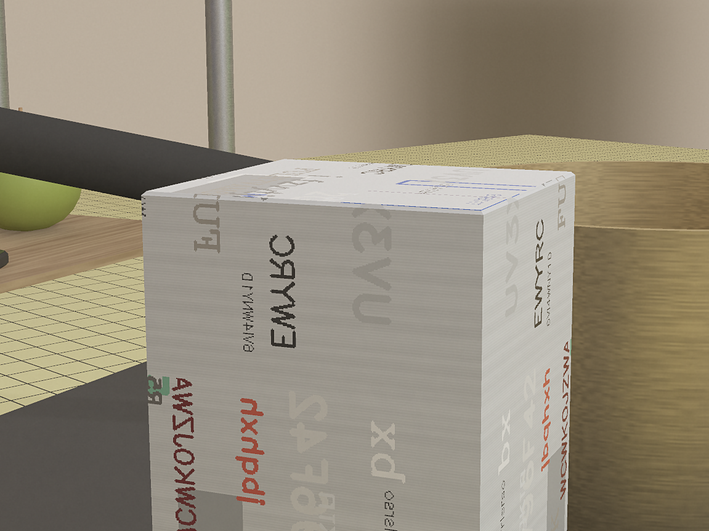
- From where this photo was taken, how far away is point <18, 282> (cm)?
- Roughly 79 cm from the viewpoint.
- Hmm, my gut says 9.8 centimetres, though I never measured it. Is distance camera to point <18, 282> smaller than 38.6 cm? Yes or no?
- no
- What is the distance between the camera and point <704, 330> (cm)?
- Estimated at 38.9 cm.
